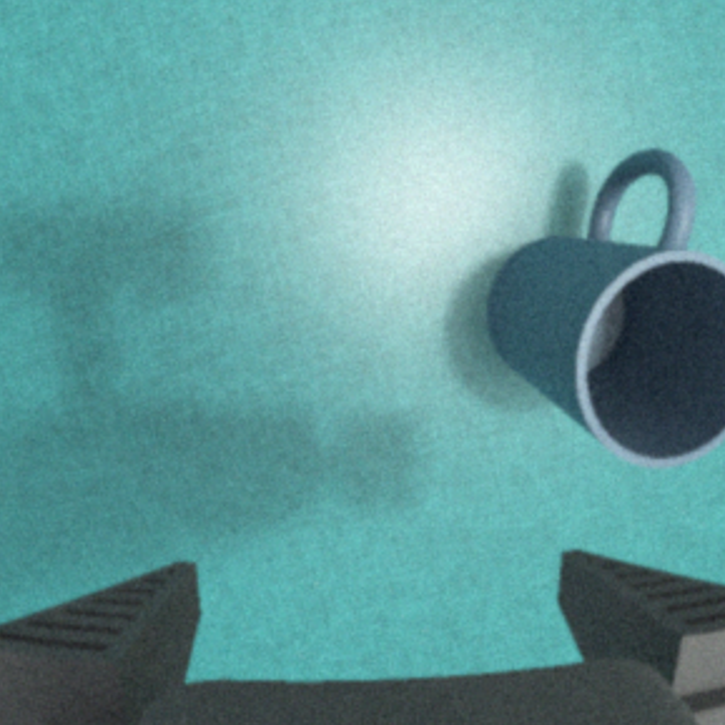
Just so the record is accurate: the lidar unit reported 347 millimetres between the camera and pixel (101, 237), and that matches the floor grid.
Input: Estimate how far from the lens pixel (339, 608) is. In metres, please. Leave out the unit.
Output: 0.402
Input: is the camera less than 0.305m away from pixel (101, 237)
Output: No
